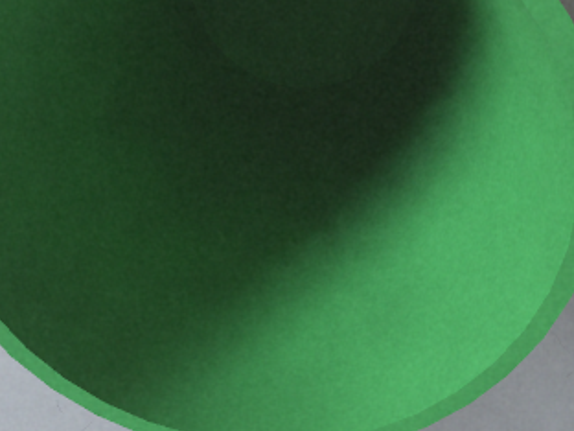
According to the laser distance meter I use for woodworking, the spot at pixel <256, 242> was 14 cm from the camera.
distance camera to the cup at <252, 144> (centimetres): 16
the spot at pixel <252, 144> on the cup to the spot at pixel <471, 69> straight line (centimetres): 5
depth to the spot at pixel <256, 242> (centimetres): 14
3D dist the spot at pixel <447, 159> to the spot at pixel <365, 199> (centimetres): 2
